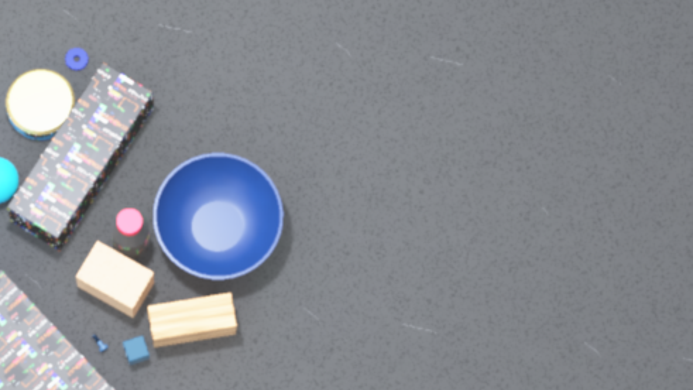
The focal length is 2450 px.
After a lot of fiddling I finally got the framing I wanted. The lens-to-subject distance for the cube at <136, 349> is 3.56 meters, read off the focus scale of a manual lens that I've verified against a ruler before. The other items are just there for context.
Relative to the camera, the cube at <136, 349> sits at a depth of 3.56 meters.
